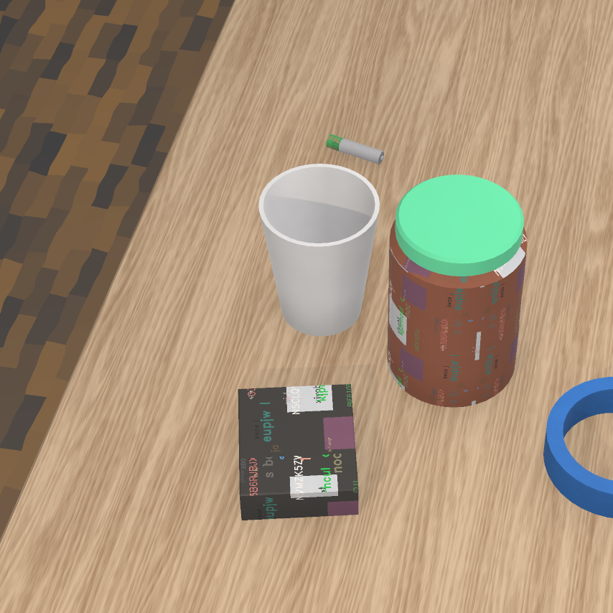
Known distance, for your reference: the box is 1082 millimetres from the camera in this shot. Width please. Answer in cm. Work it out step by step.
Depth ≈ 108.2 cm, as given
Opposite edges: (239, 454), (355, 449)
Size in the image = √((355 − 239)² + (454 − 449)²) = 116 px
Focal length ≈ 1740 px
Actual size = depth × size in the image ÷ focal length = 108.2 × 116 ÷ 1740 = 7.2 cm
